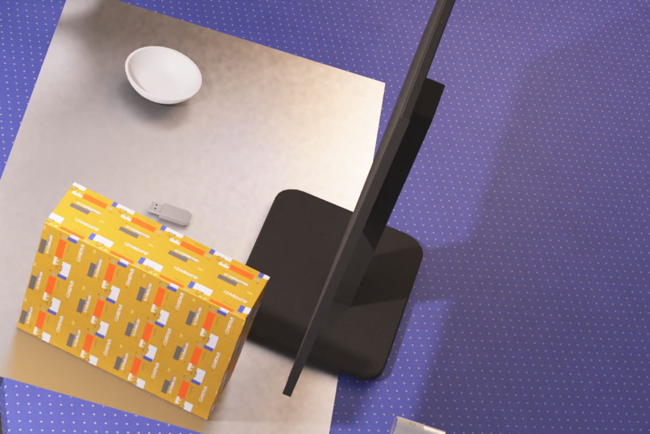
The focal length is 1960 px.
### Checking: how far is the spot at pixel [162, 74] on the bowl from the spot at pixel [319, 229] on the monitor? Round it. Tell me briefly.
Close to 0.3 m.

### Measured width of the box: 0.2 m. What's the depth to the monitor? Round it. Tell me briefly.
2 m.

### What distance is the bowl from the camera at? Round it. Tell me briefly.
2.1 m from the camera.

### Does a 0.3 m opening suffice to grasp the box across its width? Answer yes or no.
yes

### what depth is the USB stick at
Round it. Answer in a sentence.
It's 1.9 m away.

